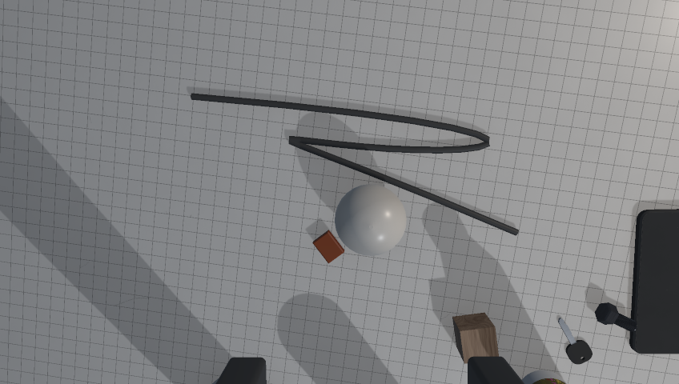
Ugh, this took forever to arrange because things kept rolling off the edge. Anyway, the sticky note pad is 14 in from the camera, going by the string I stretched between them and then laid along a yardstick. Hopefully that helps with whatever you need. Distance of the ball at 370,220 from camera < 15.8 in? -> Yep.
